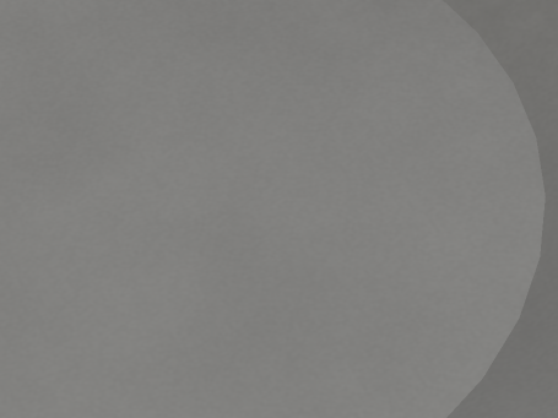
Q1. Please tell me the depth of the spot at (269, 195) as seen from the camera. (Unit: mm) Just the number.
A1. 446

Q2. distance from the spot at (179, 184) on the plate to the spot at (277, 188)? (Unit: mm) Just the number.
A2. 13

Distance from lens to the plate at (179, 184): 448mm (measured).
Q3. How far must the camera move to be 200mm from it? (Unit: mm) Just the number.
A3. 248

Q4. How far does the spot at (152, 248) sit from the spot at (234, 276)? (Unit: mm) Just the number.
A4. 12

